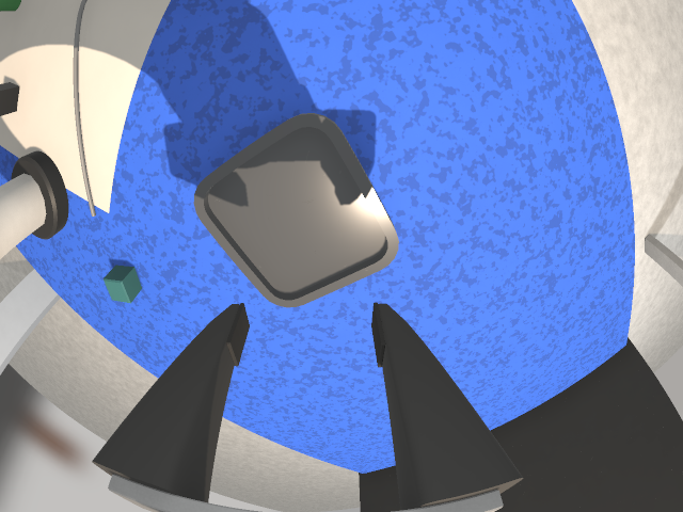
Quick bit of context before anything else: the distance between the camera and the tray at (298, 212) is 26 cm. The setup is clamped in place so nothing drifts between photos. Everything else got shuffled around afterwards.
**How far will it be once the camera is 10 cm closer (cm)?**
16 cm

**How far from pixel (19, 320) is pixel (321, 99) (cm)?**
200.6 cm

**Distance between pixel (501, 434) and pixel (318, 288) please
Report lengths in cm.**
60.3 cm

